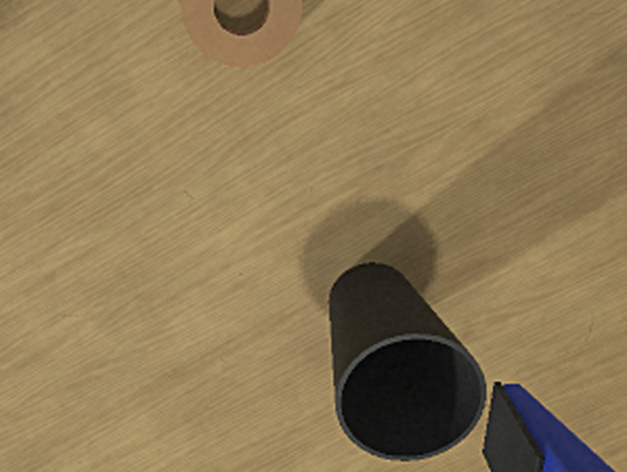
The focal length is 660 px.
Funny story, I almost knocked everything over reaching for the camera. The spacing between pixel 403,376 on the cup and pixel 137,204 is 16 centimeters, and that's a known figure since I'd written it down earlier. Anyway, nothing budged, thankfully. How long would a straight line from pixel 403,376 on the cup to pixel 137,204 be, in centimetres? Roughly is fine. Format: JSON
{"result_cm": 16}

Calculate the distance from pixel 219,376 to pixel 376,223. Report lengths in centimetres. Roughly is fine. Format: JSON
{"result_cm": 13}

